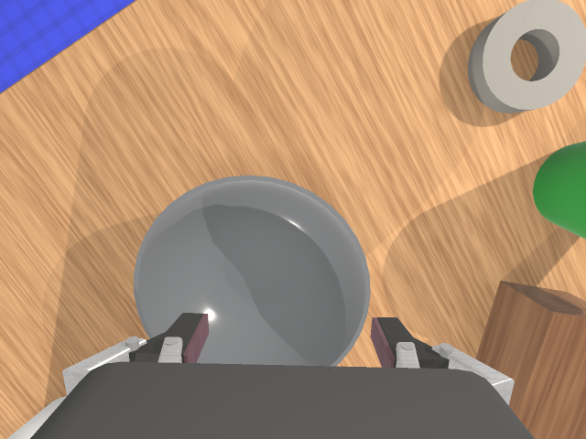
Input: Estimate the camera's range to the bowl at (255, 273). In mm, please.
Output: Around 260 mm
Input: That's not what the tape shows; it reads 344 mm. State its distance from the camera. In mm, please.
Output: 344 mm
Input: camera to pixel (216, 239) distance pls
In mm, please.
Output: Around 334 mm
